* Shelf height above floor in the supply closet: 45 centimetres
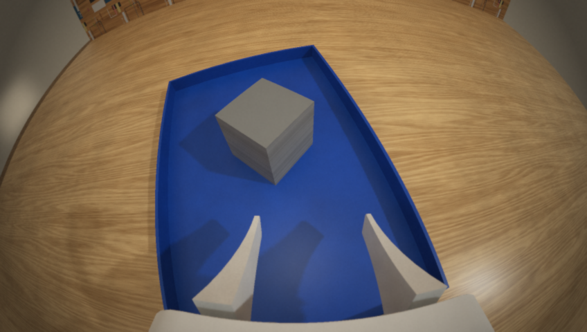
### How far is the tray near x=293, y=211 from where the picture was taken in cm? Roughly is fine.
16 centimetres

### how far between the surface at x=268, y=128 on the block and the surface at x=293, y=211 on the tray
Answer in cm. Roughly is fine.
6 centimetres

